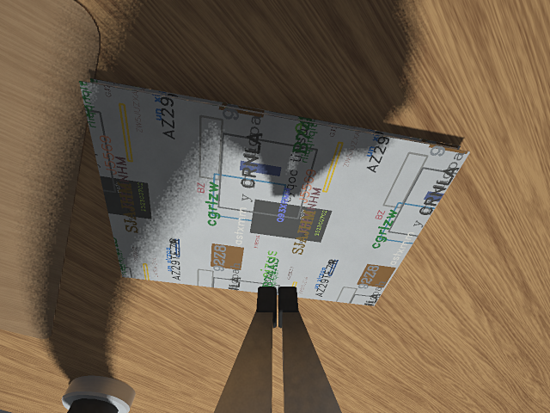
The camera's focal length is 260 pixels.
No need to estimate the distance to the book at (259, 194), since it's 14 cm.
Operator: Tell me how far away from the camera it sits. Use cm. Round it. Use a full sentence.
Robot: Along the camera's viewing axis, the book at (259, 194) is 14 cm out.
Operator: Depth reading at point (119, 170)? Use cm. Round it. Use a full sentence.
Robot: Point (119, 170) is at a depth of 13 cm.
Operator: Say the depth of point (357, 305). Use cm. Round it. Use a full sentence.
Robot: Point (357, 305) sits 21 cm from the camera.
